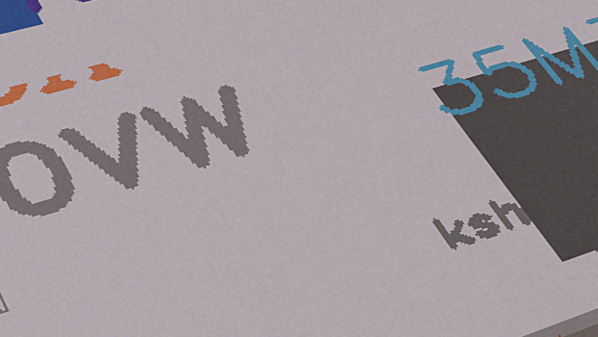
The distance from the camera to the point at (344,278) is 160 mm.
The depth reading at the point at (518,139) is 176 mm.
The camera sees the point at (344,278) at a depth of 160 mm.
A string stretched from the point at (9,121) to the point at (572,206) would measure 60 mm.
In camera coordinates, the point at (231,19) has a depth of 186 mm.
